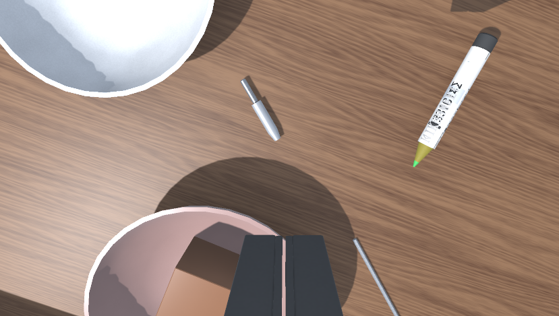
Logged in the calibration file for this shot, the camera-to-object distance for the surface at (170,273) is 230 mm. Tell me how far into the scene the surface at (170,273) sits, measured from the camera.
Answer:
230 mm.
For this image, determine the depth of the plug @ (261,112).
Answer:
Approx. 204 mm.
